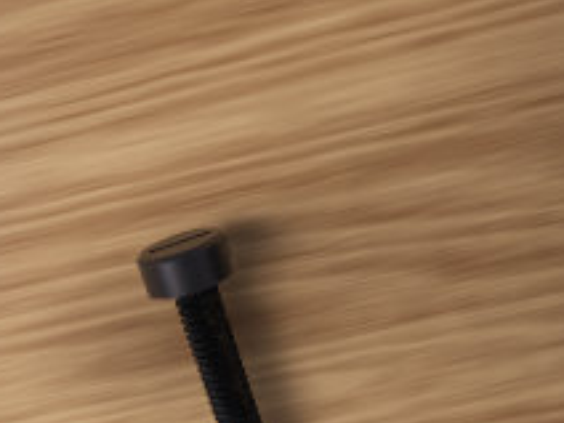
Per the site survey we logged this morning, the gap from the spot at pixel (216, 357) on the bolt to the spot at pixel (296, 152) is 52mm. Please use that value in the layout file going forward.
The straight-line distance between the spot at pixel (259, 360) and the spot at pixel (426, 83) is 77mm.
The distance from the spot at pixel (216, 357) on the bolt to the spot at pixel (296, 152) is 52mm.
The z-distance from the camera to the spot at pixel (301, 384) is 173mm.
